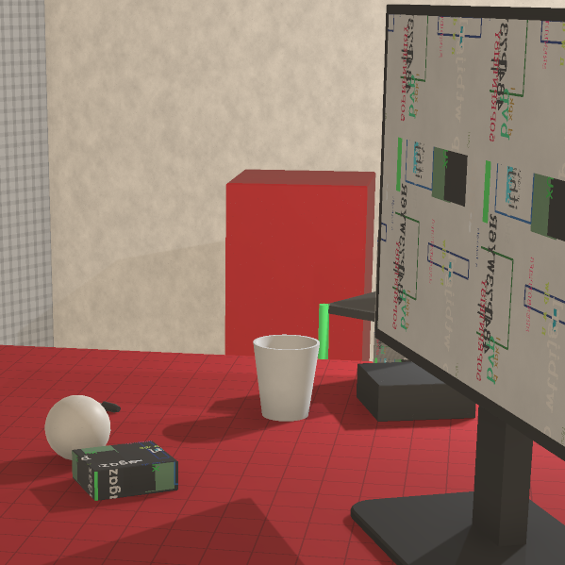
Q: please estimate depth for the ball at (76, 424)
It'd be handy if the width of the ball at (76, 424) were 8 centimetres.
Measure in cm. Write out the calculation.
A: True size ≈ 6.5 cm
Edges: (46, 437), (106, 412)
Size in pixels = √((106 - 46)² + (437 - 412)²) = 65 px
Focal length ≈ 1460 px
Depth = focal length · true size / size in pixels = 1460 · 6.5 / 65 = 146.0 cm
